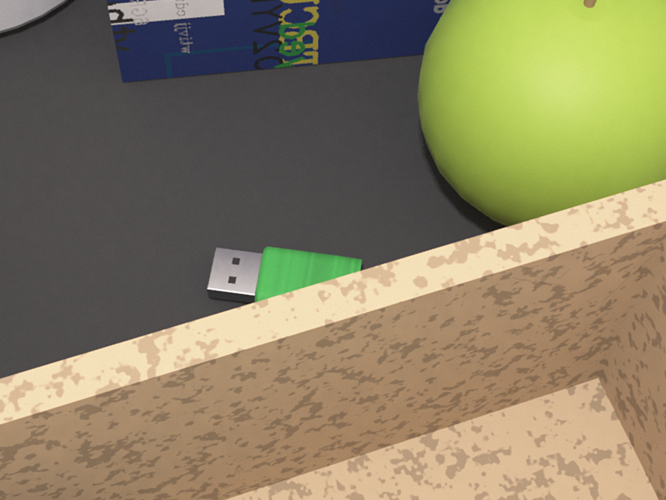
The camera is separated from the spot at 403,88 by 350 millimetres.
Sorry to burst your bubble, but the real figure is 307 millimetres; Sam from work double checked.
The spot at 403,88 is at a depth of 307 millimetres.
